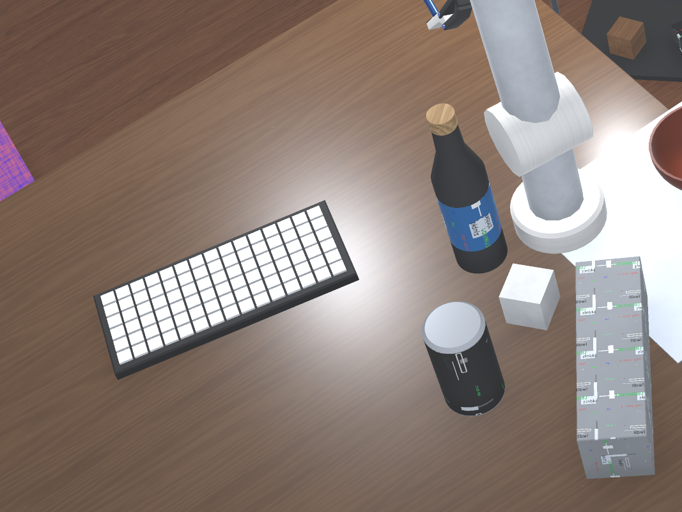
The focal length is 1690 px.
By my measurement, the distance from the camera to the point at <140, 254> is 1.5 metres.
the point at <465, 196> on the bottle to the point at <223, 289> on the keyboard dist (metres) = 0.24
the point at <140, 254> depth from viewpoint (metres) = 1.5
